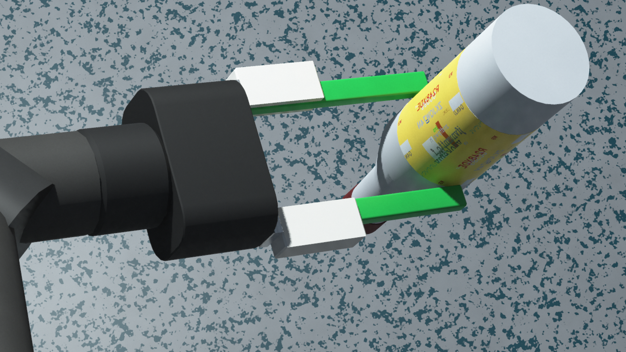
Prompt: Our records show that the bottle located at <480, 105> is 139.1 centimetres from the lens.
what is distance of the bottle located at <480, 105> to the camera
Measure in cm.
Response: 139.1 centimetres.

